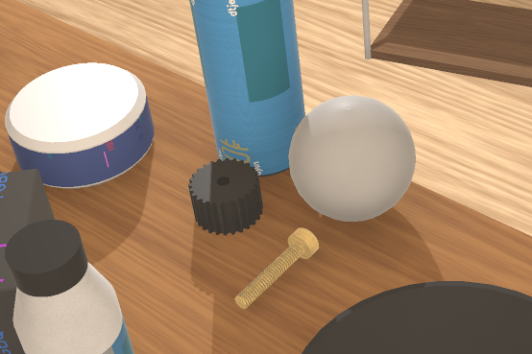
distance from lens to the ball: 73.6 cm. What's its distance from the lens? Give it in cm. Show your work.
Distance from the camera: about 73.6 cm (as stated)
No estimate is needed, so the answer is 73.6 cm.
